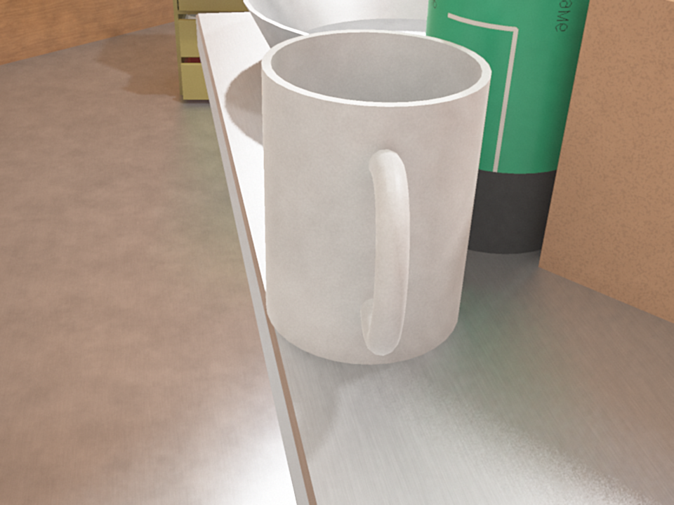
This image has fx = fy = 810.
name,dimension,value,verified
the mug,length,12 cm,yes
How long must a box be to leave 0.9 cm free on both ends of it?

13.8 cm

